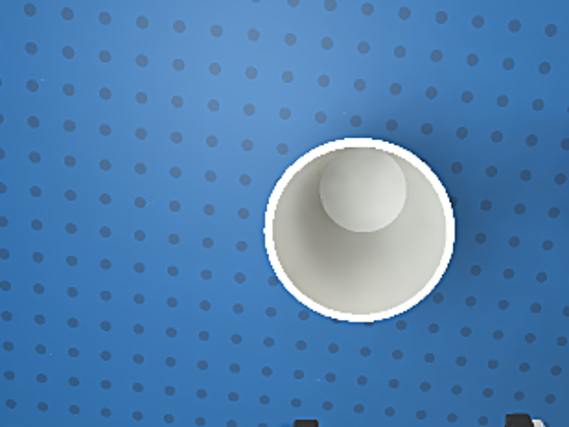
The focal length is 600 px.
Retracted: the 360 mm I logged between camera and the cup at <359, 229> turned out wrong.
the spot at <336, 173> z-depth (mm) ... 326
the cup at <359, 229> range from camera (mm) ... 331
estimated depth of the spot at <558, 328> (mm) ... 332
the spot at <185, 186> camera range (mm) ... 344
